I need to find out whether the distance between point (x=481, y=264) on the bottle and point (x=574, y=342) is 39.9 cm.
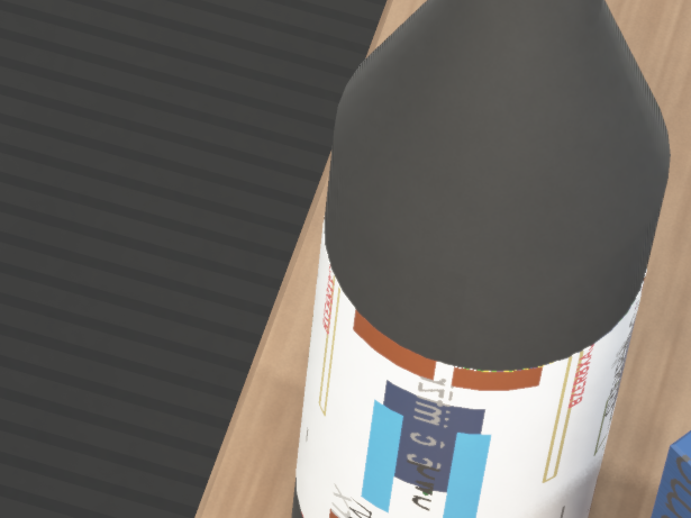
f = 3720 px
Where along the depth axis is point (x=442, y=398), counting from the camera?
85.6 cm
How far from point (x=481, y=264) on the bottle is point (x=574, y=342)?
4.2 cm
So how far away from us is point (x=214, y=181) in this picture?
196.3 cm
